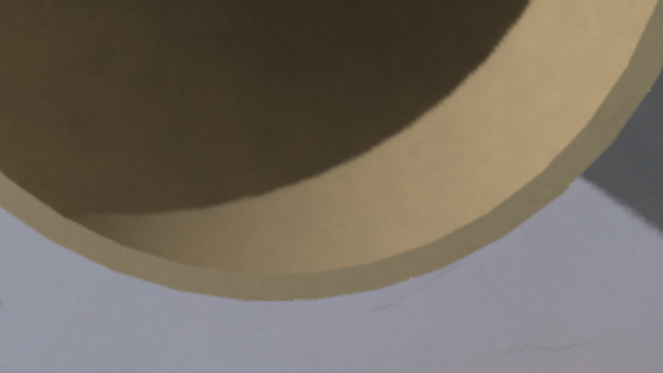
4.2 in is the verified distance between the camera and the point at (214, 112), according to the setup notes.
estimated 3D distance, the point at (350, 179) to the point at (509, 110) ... 0.6 in.
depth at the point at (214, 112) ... 4.2 in.
